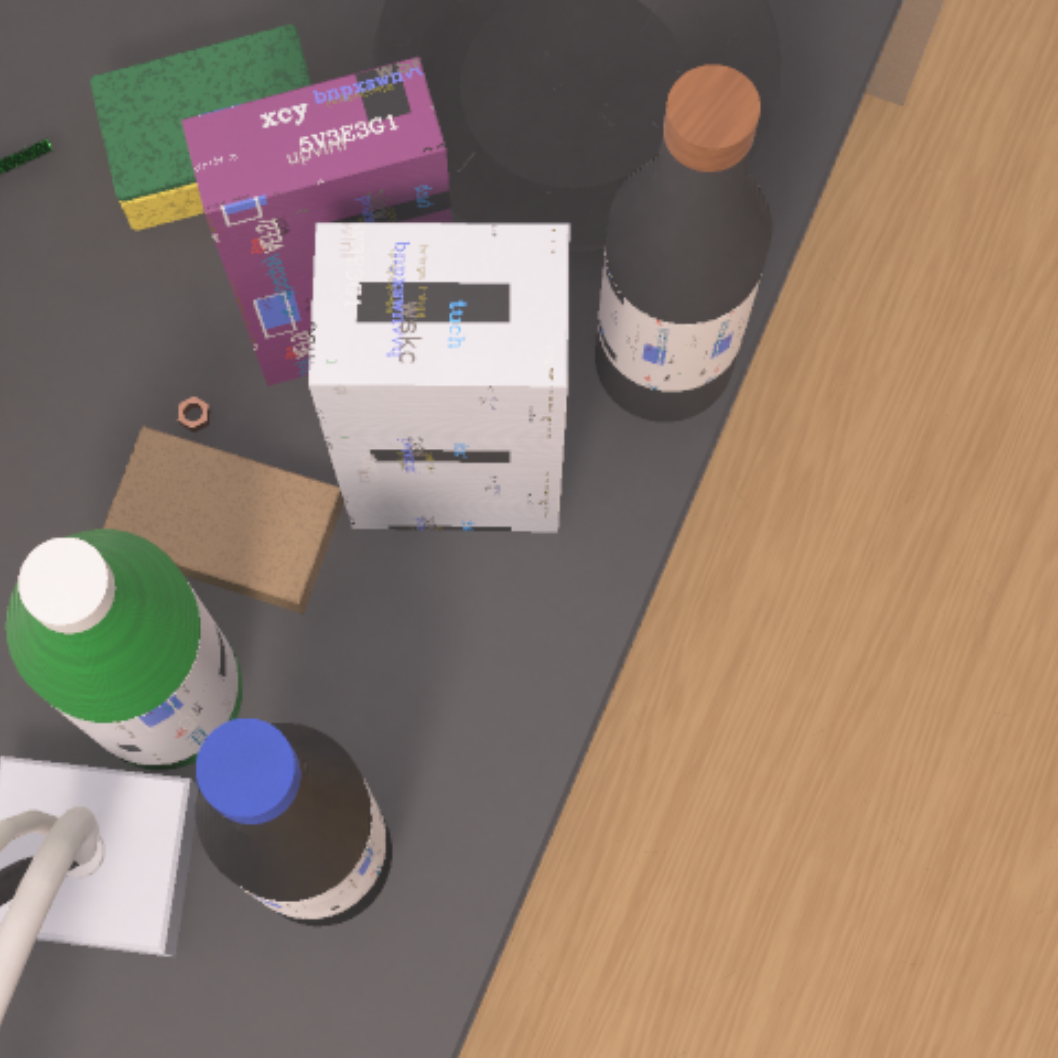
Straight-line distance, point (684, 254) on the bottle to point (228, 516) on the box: 236 millimeters.
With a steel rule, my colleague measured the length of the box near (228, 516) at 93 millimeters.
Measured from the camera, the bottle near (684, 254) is 700 millimeters away.
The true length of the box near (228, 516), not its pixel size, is 93 millimeters.
